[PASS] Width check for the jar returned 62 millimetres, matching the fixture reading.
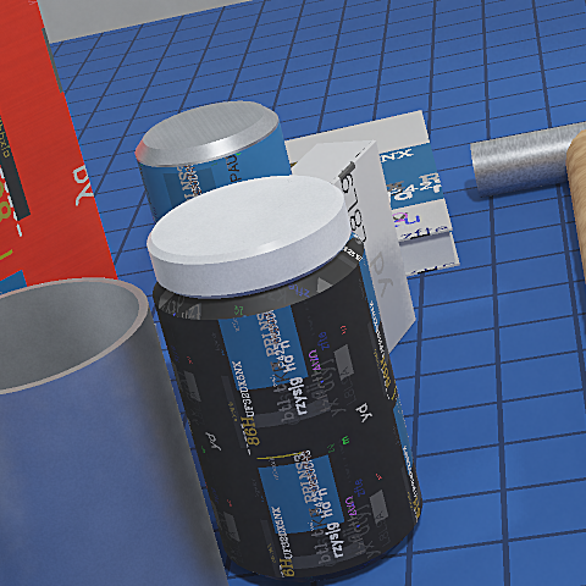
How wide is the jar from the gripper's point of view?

62 millimetres

